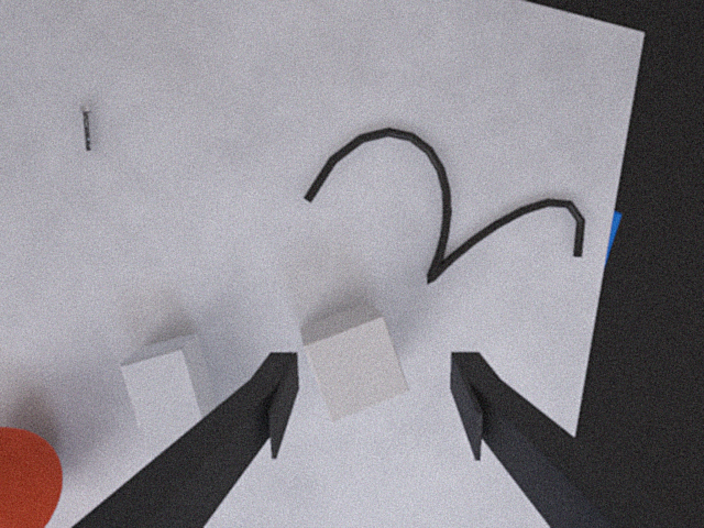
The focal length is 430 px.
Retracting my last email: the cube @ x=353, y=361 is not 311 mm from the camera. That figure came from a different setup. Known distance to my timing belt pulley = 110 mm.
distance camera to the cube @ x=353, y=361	233 mm
